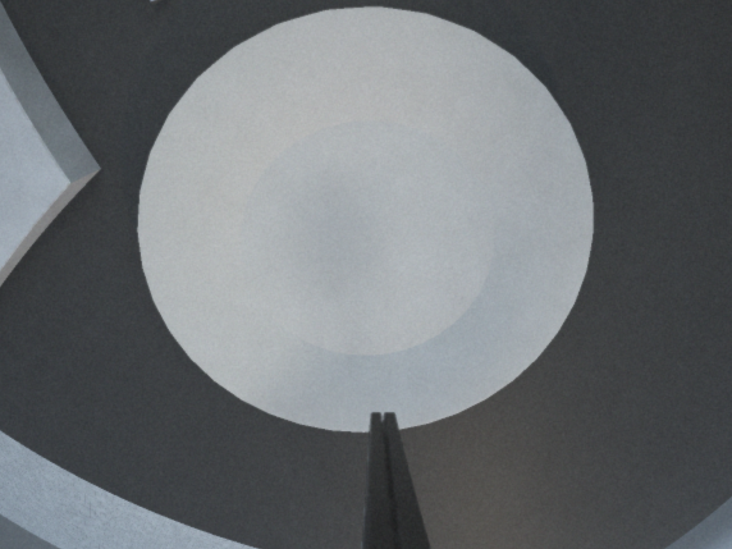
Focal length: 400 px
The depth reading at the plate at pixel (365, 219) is 17 cm.
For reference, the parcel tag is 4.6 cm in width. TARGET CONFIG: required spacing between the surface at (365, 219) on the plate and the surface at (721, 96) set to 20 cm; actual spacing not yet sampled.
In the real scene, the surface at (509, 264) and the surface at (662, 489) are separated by 39.2 cm, point to point.
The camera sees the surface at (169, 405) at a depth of 22.4 cm.
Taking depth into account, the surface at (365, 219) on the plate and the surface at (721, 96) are 20.9 cm apart.
